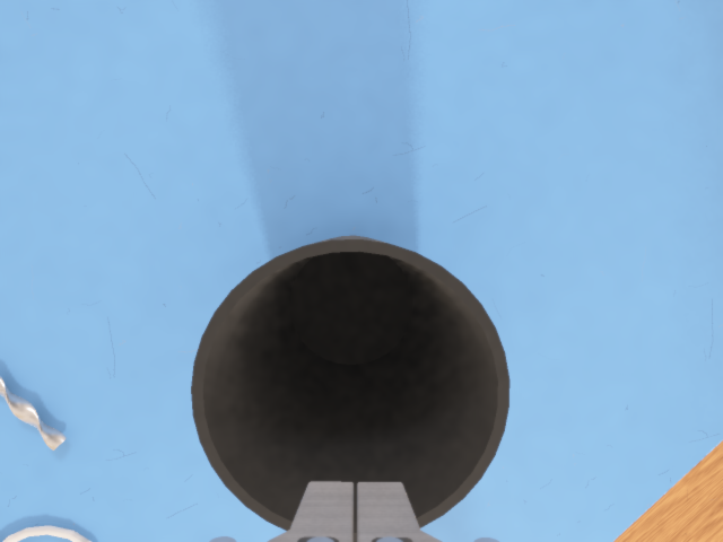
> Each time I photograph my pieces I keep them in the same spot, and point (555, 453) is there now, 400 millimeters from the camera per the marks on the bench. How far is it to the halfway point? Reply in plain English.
That comes to 200 millimeters.
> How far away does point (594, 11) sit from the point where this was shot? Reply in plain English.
Depth: 359 millimeters.
